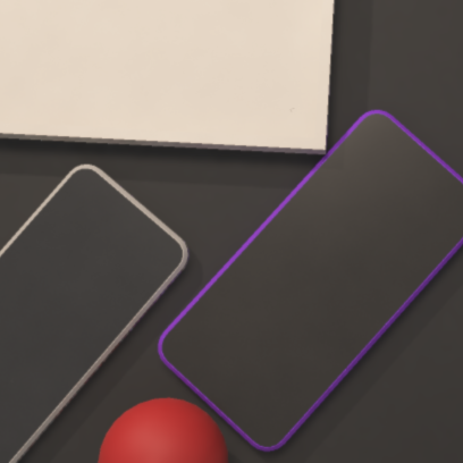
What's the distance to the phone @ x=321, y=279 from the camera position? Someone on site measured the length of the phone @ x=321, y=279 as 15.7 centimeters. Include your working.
Physical span = 15.7 cm, as given
Edges: (209, 404), (435, 155)
Span in the image = sqrt((435 - 209)^2 + (404 - 155)^2) = 336 px
Focal length ≈ 1070 px
Depth = focal length * physical span / span in the image = 1070 * 15.7 / 336 = 50.0 cm
